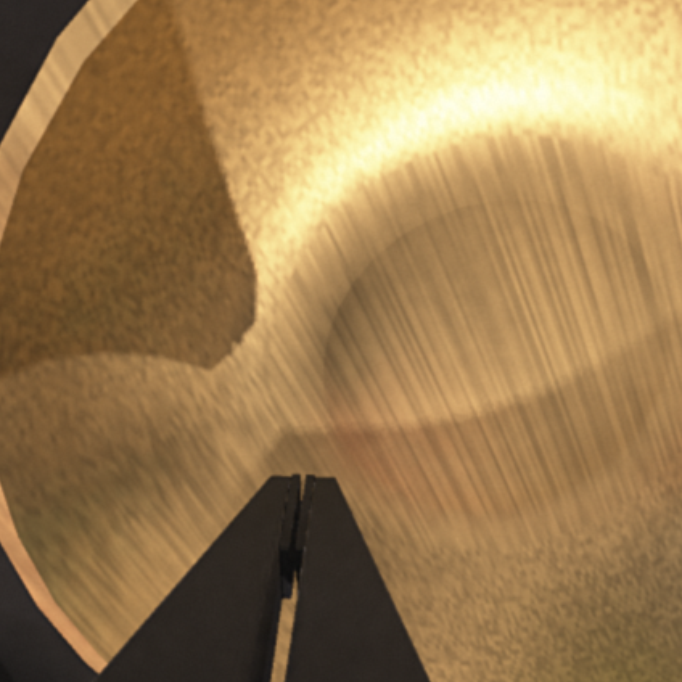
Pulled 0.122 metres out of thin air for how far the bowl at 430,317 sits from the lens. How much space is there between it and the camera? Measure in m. The bowl at 430,317 sits about 0.116 metres away.
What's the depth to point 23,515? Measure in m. The depth is 0.091 metres.
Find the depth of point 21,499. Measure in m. About 0.09 metres from the camera.
